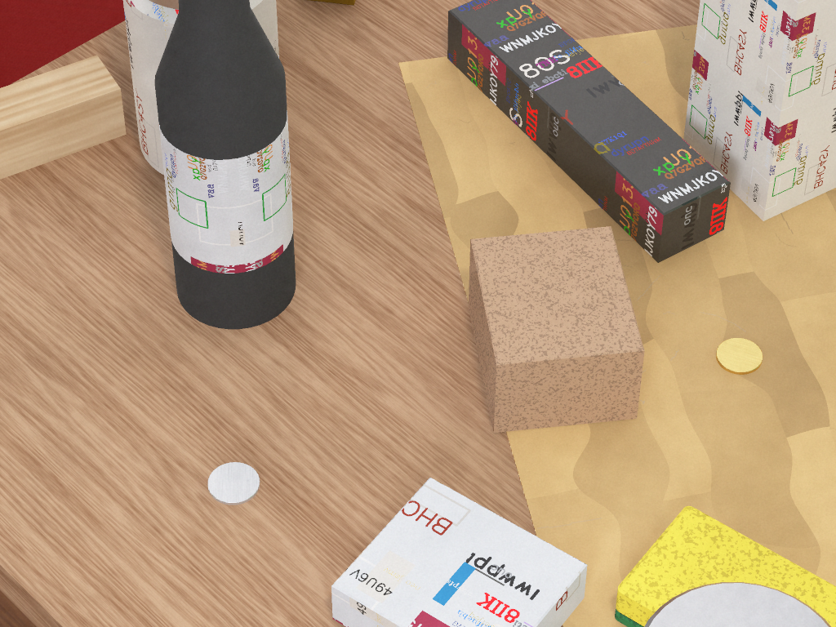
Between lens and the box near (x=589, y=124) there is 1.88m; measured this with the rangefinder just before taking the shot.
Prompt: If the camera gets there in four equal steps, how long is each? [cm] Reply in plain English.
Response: It works out to 47 centimeters.

